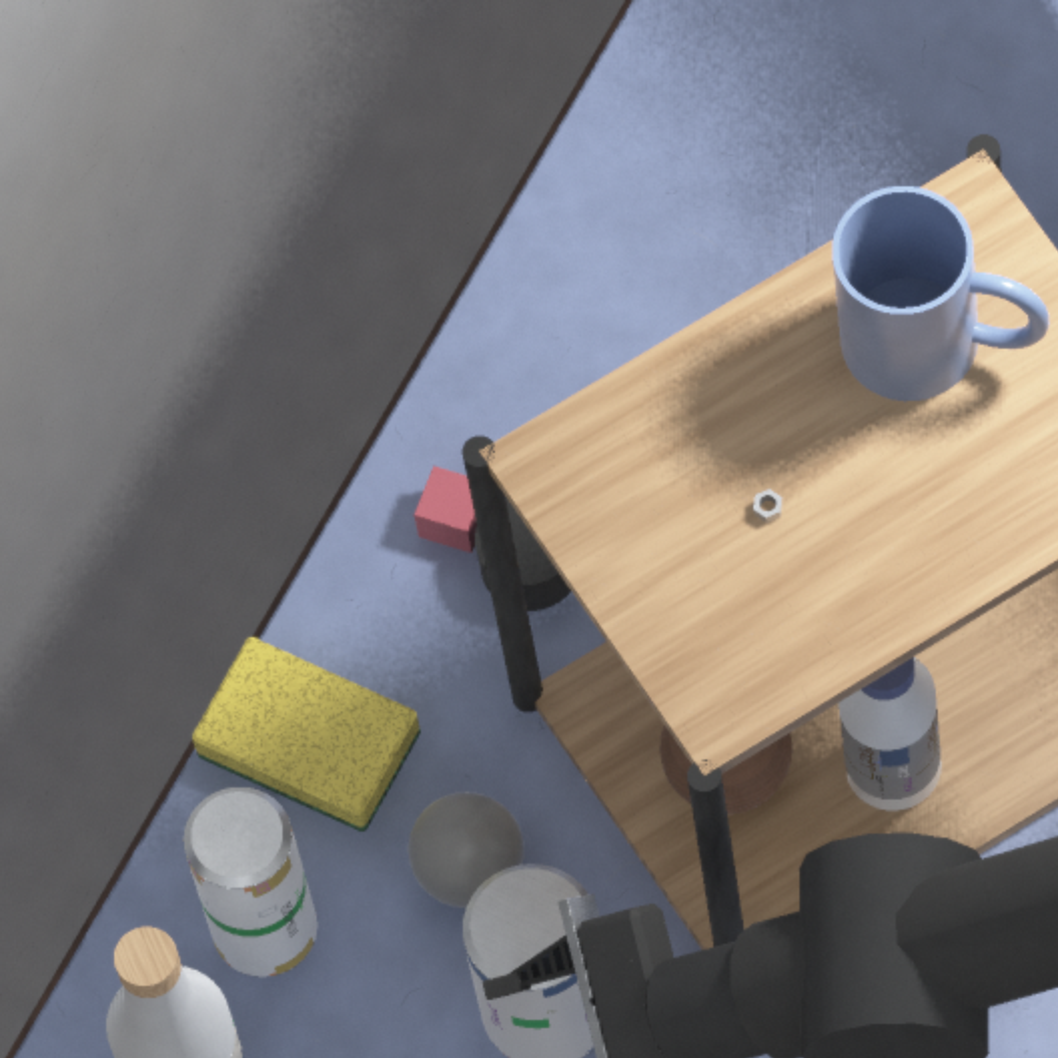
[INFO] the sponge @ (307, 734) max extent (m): 0.1
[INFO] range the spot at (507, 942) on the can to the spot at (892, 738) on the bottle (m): 0.22
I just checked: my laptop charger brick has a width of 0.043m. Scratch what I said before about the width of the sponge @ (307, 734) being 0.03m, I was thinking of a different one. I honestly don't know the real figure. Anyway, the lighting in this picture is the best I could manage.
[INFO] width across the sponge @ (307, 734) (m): 0.07
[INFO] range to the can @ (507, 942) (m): 4.09
